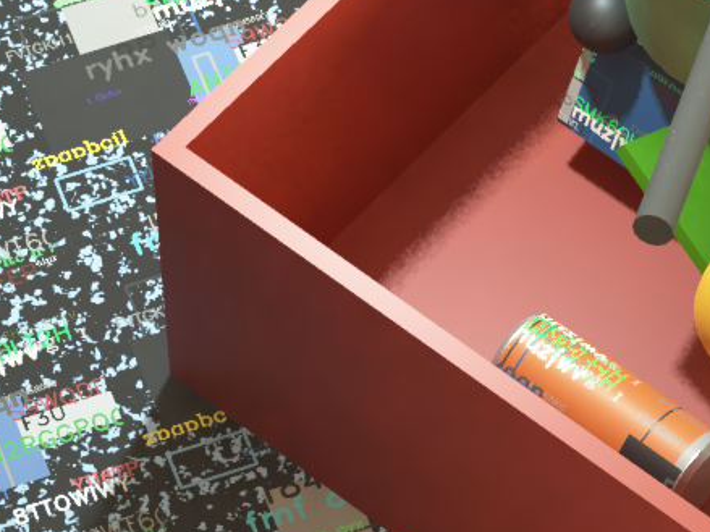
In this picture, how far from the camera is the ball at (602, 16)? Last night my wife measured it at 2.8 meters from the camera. 2.8 meters
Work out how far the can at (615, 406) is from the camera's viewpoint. 2.76 meters
